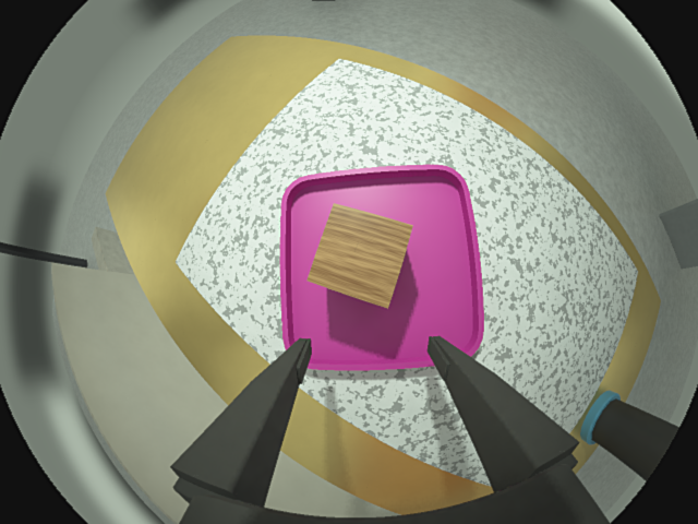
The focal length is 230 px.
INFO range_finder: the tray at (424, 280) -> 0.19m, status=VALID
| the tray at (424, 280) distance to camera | 0.19m. |
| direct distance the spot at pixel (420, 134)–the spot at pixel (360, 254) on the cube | 0.161m. |
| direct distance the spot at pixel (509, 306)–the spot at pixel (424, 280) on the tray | 0.091m. |
